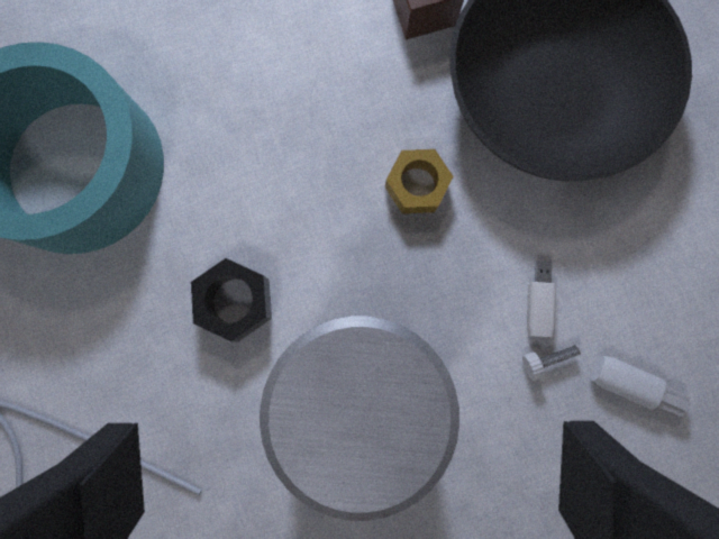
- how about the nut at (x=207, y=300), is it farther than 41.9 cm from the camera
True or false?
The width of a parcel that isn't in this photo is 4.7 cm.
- False.
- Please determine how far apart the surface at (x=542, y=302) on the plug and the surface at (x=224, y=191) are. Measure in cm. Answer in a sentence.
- They're about 18.8 cm apart.
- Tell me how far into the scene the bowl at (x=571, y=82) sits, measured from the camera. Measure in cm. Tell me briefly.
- 33.7 cm.
